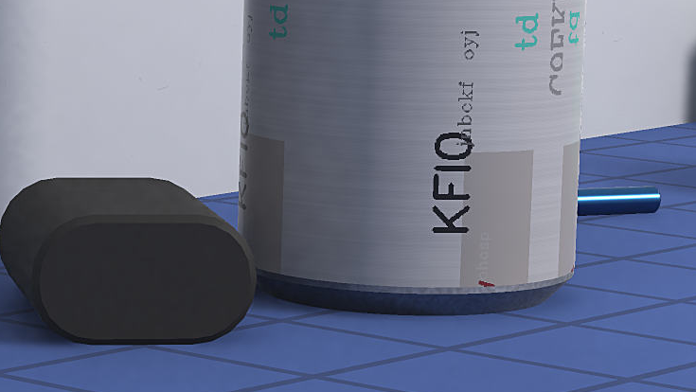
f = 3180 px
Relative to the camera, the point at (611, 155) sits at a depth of 69 cm.
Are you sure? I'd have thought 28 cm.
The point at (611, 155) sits 69 cm from the camera.
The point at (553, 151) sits 48 cm from the camera.
